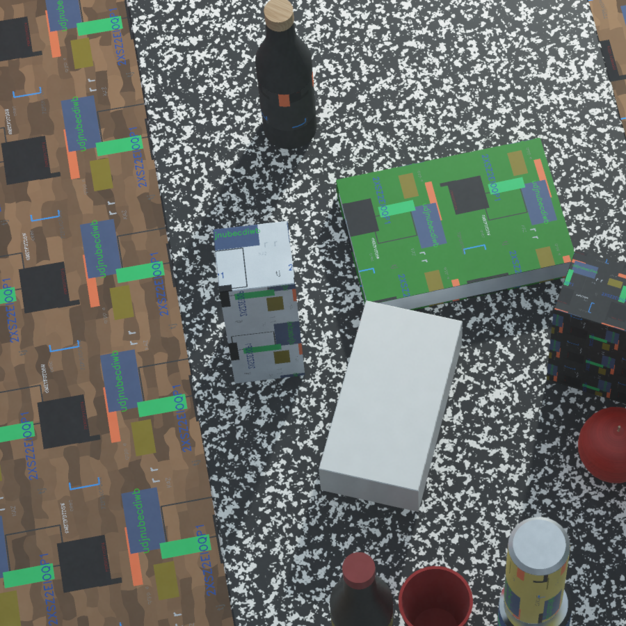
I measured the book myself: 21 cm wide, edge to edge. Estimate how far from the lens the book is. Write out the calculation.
True size = 21.0 cm (your figure)
Edges: (441, 157), (471, 297)
Size in pixels = sqrt((471 - 441)**2 + (297 - 157)**2) = 143 px
Focal length ~ 2390 px
Distance from the camera = focal length * true size / size in pixels = 2390 * 21.0 / 143 = 351.0 cm
